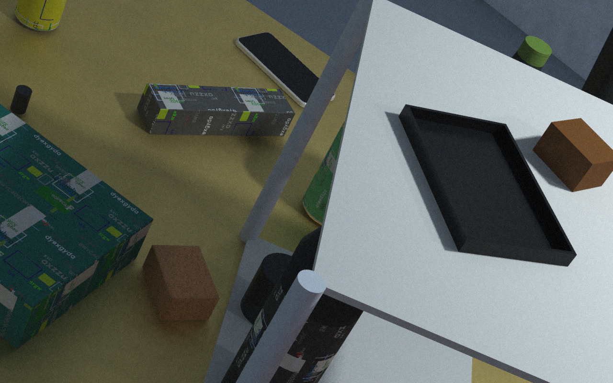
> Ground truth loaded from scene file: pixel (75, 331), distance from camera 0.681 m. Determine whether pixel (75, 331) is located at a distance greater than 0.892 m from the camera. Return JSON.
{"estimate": false}
